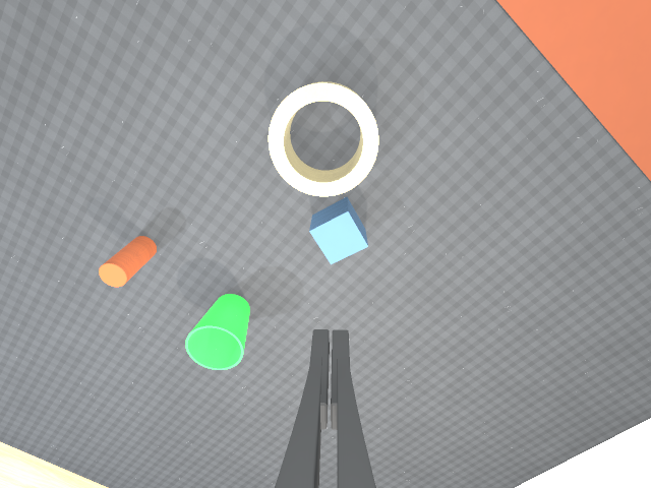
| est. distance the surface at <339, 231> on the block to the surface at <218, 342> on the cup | 9 in |
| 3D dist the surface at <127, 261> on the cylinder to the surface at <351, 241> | 9.9 in |
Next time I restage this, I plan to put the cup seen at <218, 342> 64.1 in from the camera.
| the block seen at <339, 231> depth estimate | 14.6 in |
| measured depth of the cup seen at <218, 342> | 17.9 in |
